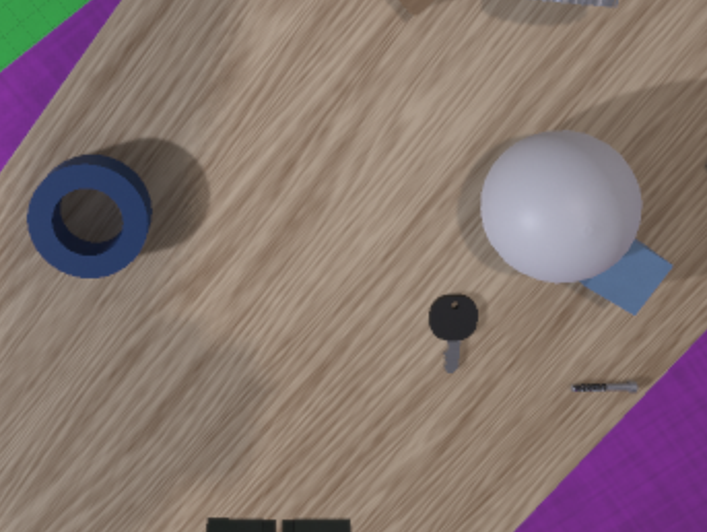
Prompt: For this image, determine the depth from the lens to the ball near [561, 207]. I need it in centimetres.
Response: ~35.4 cm.

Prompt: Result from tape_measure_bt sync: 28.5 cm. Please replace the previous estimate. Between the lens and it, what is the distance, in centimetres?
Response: 28.5 cm.

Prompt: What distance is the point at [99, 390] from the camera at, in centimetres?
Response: ~34.5 cm.

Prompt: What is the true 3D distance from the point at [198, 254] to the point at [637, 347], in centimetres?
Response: ~18.2 cm.

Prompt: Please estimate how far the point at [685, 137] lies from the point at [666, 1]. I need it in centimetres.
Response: ~5.2 cm.

